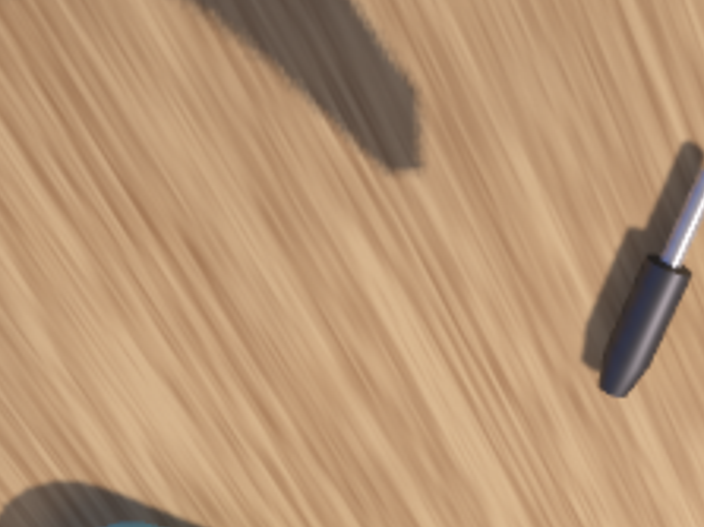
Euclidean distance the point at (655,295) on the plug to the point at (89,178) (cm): 9.9
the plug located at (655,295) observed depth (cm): 18.2
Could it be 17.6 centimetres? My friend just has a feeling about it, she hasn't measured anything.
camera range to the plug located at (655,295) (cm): 18.2
